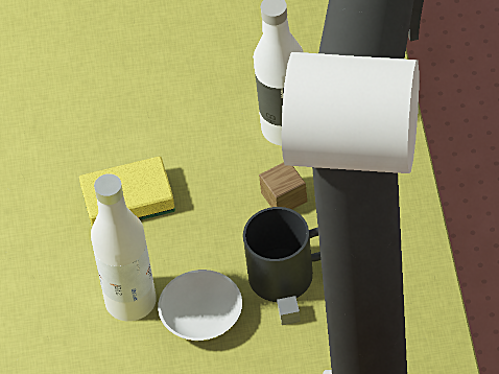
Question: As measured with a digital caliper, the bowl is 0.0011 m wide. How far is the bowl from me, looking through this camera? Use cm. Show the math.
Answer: 0.0011 m can't be right, so I'll go by the picture.
Physical size ≈ 9.6 cm
Edge pixels: (159, 305), (241, 305)
Size in the image = 241 - 159 = 82 px
Focal length ≈ 2600 px
Distance = focal length × physical size / size in the image = 2600 × 9.6 / 82 = 304.4 cm
